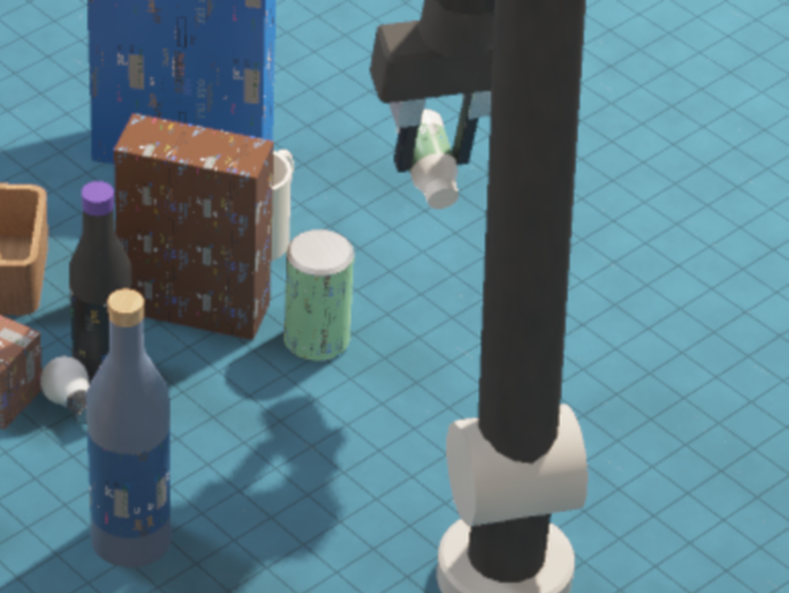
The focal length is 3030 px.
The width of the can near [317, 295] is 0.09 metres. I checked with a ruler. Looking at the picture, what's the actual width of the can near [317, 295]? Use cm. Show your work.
True size ≈ 9.0 cm (as stated)
No estimate is needed, so the answer is 9.0 cm.
